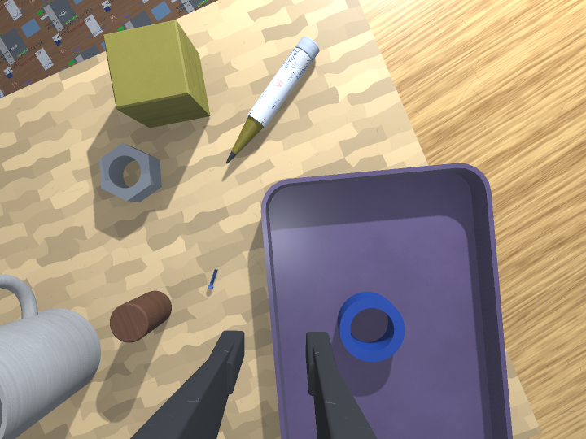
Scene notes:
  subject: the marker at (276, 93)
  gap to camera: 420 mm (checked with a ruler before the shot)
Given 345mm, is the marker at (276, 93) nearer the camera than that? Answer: no
